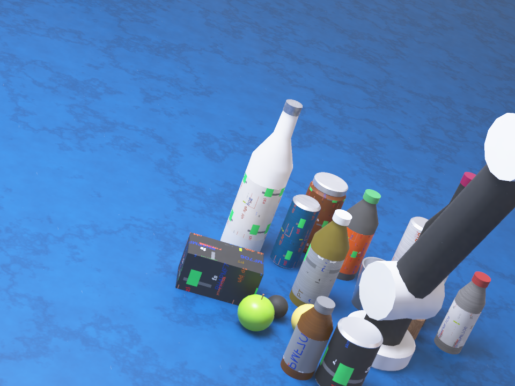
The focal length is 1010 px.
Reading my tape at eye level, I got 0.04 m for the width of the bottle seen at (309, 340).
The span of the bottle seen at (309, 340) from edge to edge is 0.04 m.
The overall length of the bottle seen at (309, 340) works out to 0.1 m.
